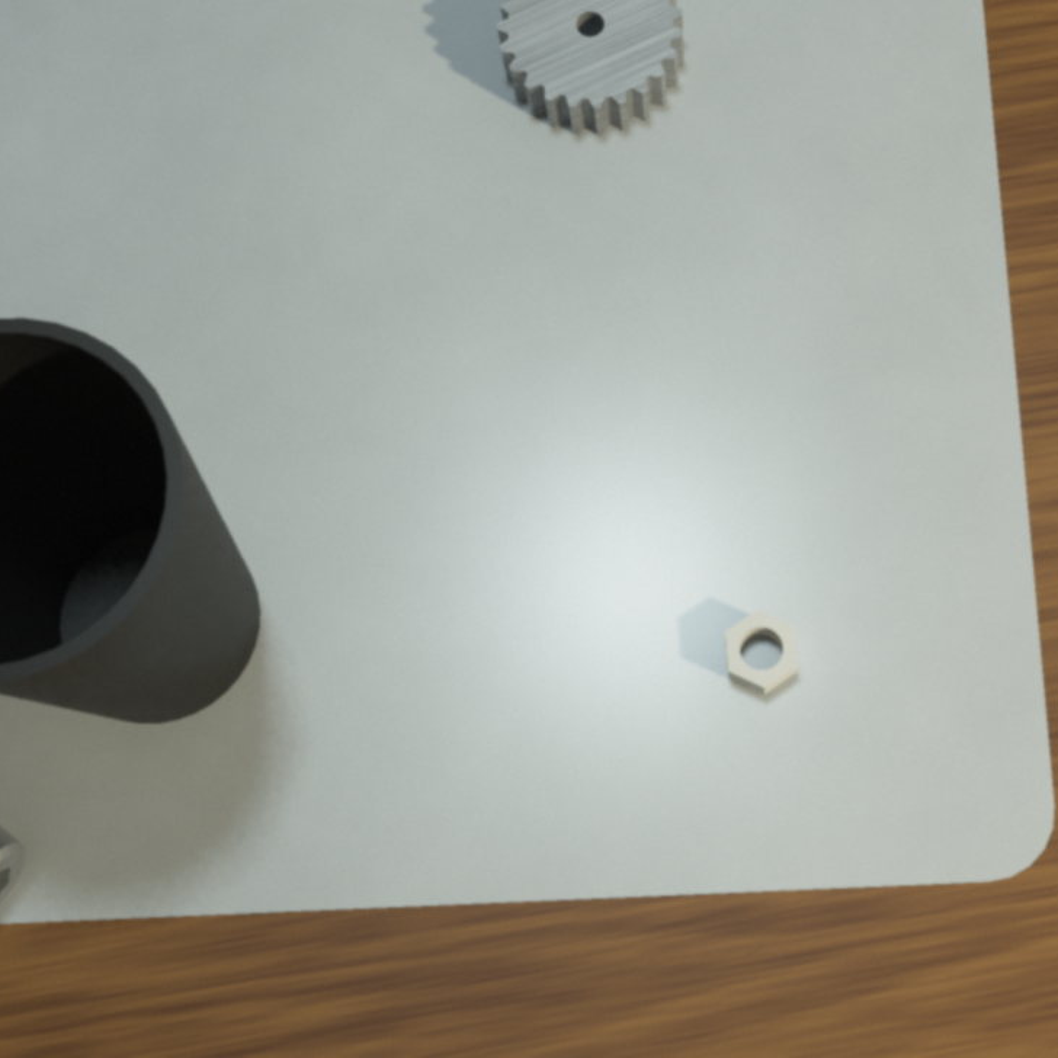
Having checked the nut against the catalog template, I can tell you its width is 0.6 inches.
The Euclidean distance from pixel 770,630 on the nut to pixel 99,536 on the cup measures 6 inches.
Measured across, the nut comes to 0.6 inches.
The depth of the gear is 18.1 inches.
